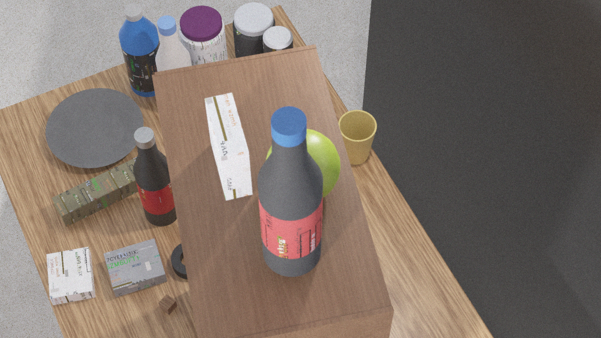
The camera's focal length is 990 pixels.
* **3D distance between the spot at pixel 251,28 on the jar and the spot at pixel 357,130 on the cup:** 26.5cm
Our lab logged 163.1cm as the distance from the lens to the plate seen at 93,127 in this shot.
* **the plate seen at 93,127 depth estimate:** 163.1cm
